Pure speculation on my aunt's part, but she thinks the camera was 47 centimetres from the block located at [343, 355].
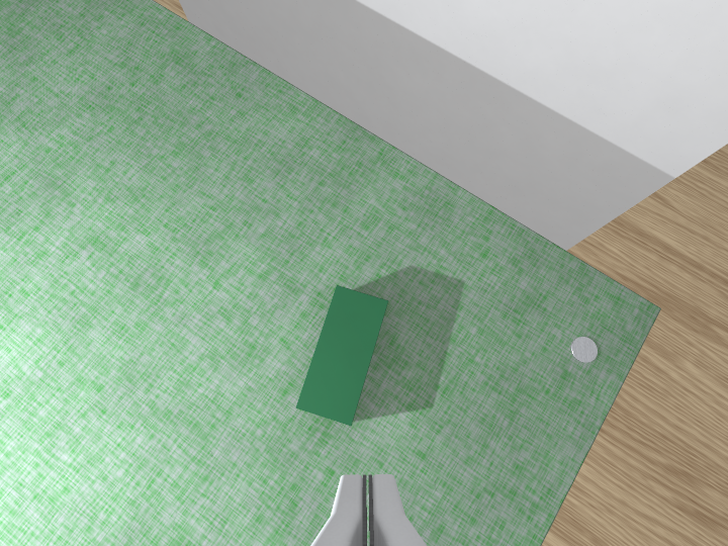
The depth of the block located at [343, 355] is 37.6 centimetres.
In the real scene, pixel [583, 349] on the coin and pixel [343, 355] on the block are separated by 24.2 centimetres, point to point.
